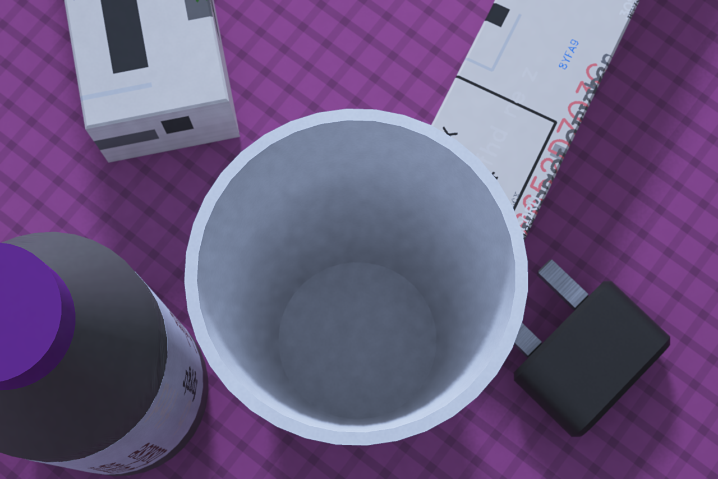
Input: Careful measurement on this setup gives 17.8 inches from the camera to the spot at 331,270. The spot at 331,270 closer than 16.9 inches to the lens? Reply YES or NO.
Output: NO
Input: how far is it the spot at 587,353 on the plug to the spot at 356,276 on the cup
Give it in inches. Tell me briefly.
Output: Straight line: 3.5 inches.
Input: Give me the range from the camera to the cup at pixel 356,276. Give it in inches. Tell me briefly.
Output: 17.8 inches.
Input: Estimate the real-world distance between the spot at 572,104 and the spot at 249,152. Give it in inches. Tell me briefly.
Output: 5.7 inches
